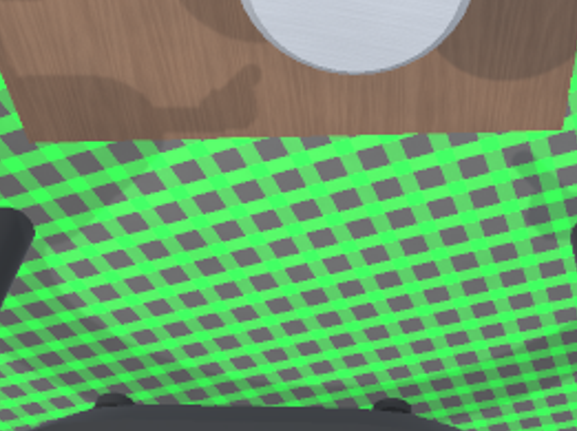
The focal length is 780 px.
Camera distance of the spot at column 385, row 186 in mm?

438mm

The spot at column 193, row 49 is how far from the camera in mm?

382mm

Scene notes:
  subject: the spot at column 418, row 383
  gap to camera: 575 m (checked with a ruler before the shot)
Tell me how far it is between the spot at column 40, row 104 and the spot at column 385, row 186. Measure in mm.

188mm

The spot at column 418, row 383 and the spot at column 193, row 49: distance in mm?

315mm

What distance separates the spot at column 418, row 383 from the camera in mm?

It looks closer to 575mm, so I'd double-check that 575 m.

